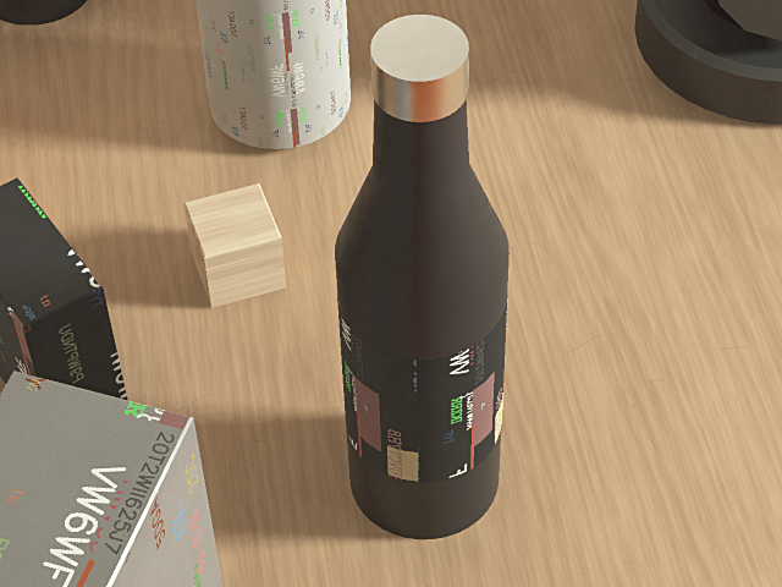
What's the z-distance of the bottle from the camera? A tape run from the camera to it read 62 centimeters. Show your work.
Distance from the camera = 62.0 cm (as stated)
So the depth is 62.0 cm.
